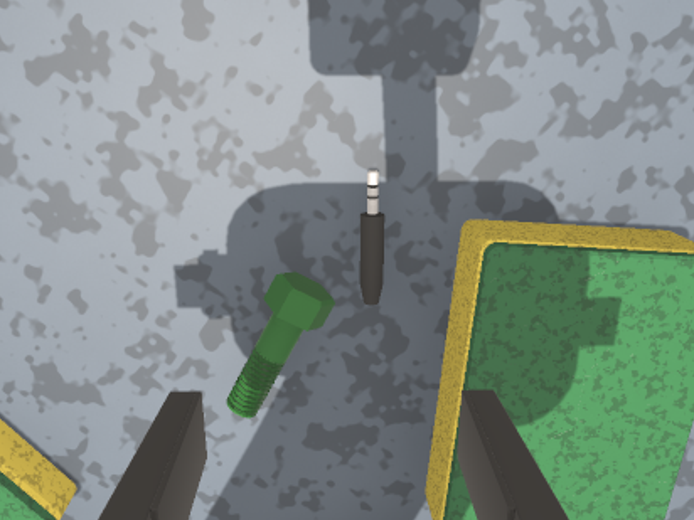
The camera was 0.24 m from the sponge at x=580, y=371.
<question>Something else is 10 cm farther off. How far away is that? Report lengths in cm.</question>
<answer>34 cm.</answer>
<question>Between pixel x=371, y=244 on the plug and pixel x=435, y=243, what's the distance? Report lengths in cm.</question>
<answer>3.1 cm.</answer>
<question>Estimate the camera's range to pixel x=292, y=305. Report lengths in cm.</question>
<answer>24.8 cm.</answer>
